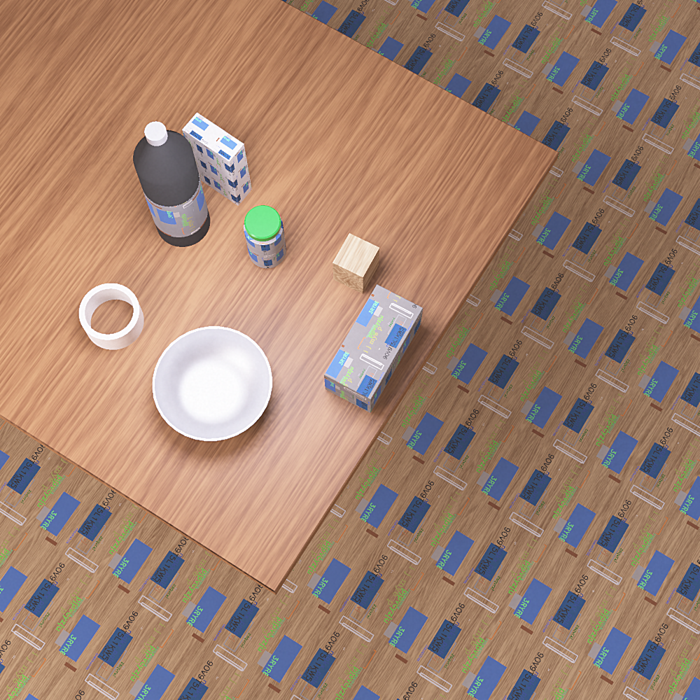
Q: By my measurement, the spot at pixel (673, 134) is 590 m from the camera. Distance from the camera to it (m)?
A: That 590 m doesn't fit this picture. I'd estimate 2.94 m.
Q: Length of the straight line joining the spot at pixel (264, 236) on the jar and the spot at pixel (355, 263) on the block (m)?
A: 0.15 m
